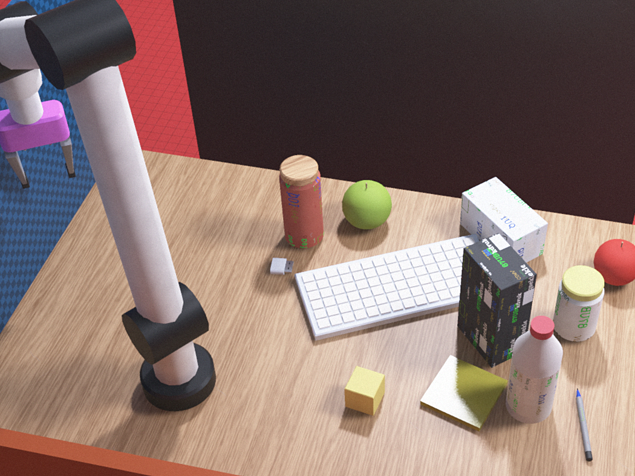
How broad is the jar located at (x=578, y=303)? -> Looks like 0.06 m.
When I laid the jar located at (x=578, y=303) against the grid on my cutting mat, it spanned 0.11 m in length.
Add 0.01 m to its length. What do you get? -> That comes to 0.12 m.
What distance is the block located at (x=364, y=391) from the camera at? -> 1.34 m.
